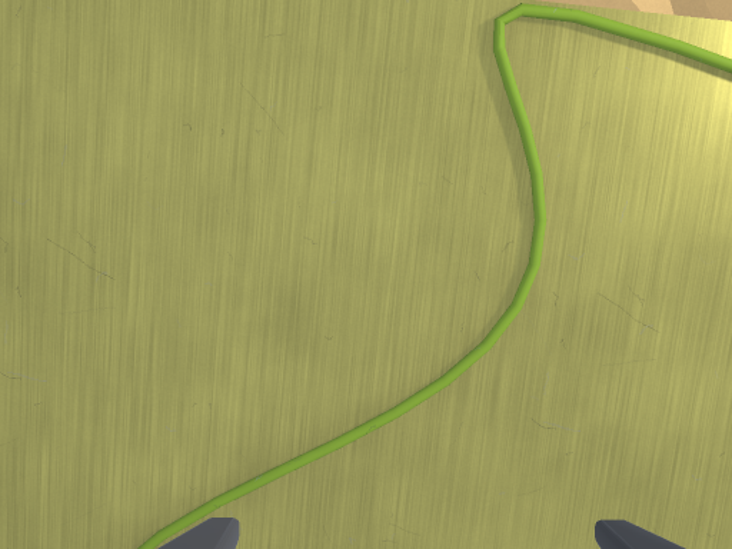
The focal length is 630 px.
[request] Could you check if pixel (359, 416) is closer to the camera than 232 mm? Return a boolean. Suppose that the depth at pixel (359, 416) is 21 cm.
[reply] True
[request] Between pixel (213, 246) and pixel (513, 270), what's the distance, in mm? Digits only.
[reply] 98
